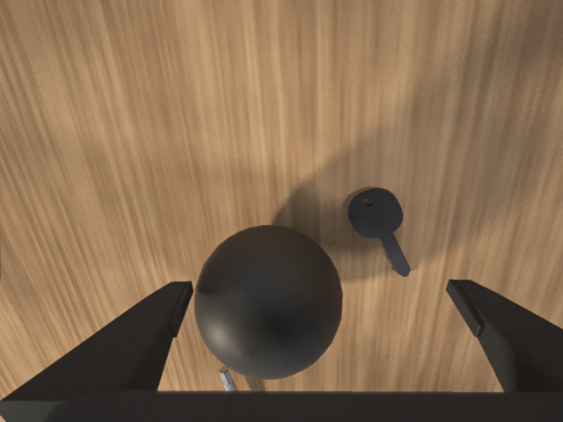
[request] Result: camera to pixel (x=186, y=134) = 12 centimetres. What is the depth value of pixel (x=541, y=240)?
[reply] 10.7 centimetres
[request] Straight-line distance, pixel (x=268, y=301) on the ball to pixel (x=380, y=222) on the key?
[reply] 5.3 centimetres
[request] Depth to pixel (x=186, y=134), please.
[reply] 12 centimetres
